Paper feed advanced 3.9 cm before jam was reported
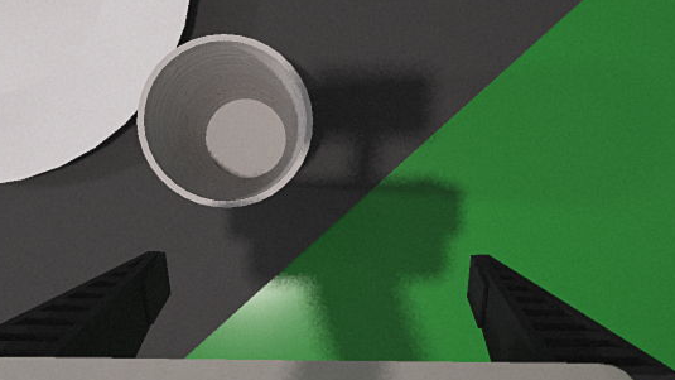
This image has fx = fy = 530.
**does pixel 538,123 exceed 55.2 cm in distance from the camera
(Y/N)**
N

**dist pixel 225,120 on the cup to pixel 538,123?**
20.8 cm

